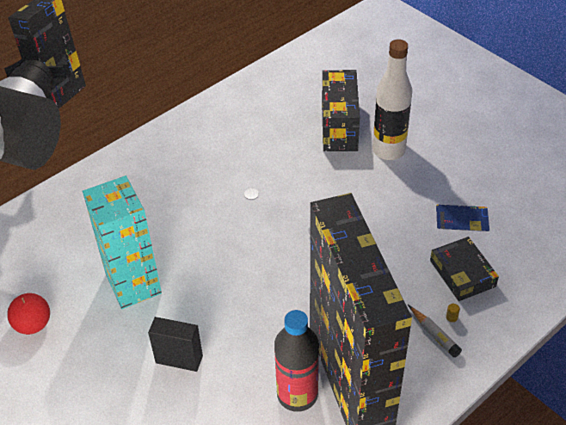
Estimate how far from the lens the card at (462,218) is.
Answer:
1.44m.
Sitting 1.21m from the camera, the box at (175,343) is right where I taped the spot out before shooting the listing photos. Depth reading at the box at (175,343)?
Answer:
1.21m.
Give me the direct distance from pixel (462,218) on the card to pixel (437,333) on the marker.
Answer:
0.25m.
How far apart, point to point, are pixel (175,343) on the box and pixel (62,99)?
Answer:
0.52m.
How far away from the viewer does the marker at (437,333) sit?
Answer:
1.27m.
